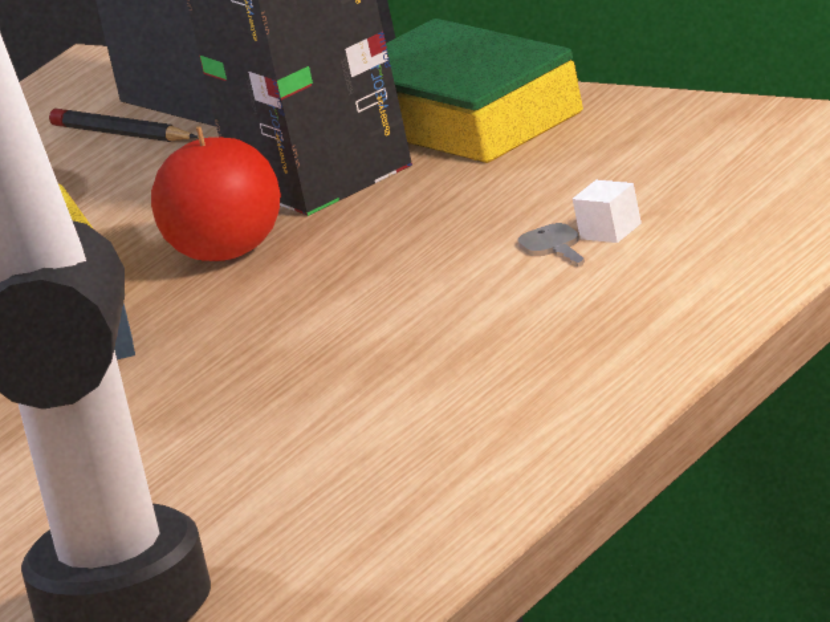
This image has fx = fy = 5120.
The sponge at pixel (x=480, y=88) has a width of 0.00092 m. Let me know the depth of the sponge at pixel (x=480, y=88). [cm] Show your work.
0.00092 m can't be right, so I'll go by the picture.
Actual size ~ 9.8 cm
Endpoints: (393, 75), (572, 115)
Size in pixels = sqrt((572 - 393)**2 + (115 - 75)**2) = 183 px
Distance = focal length * actual size / size in pixels = 5120 * 9.8 / 183 = 274.2 cm
